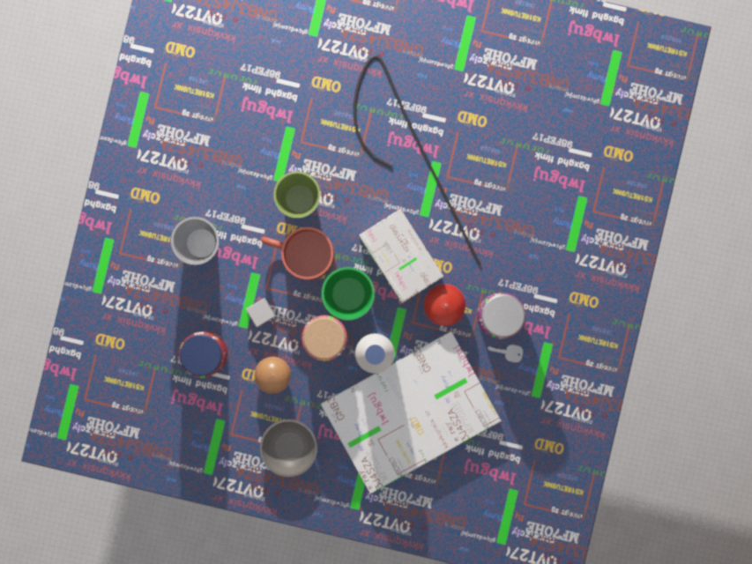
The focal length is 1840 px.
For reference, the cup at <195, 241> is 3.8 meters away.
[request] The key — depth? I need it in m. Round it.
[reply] 3.8
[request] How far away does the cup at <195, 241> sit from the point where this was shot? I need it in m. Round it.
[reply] 3.8
